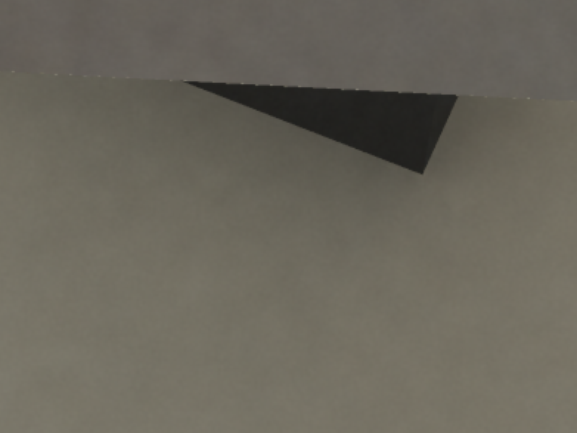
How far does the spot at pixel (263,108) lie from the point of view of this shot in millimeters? Around 400 millimeters
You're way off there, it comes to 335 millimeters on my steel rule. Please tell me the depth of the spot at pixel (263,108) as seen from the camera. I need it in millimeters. 335 millimeters
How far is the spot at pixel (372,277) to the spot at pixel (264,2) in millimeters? Around 164 millimeters
